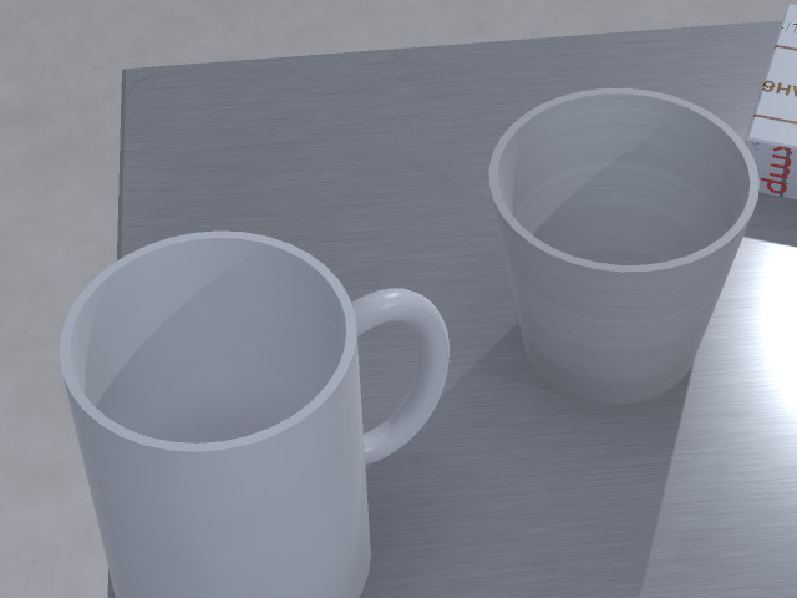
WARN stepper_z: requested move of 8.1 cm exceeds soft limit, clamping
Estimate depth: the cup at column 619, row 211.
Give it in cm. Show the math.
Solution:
Actual size ≈ 8.3 cm
Edge pixels: (492, 194), (722, 285)
Apparent size = √((722 - 492)² + (285 - 194)²) = 247 px
Focal length ≈ 1890 px
Distance = focal length · actual size / apparent size = 1890 · 8.3 / 247 = 63.5 cm
